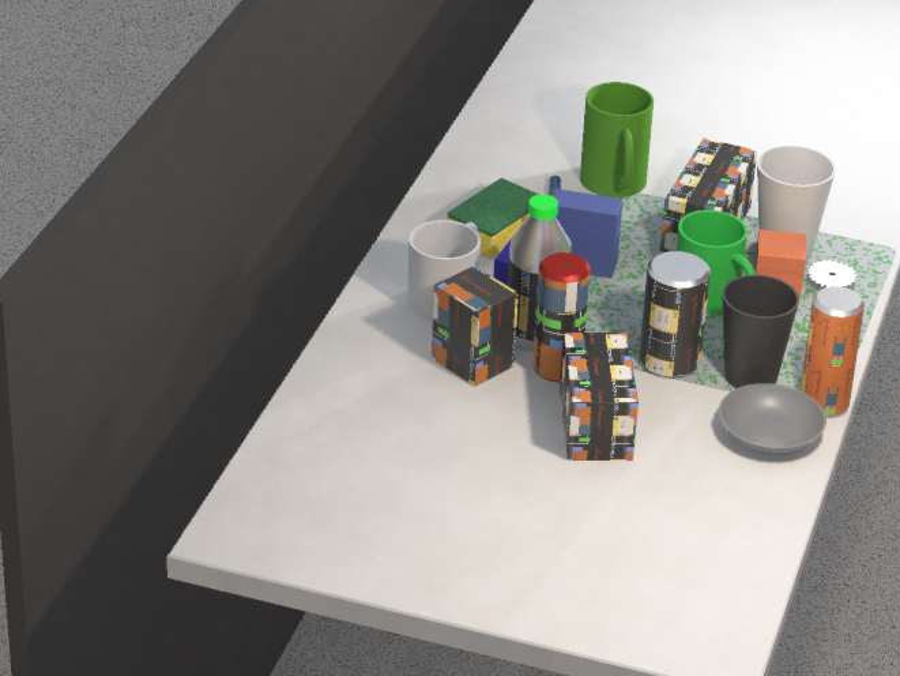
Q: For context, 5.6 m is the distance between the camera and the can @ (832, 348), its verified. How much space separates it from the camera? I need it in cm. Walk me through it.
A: Distance = 560.0 cm, as given
There's nothing to calculate: the depth is 560.0 cm.
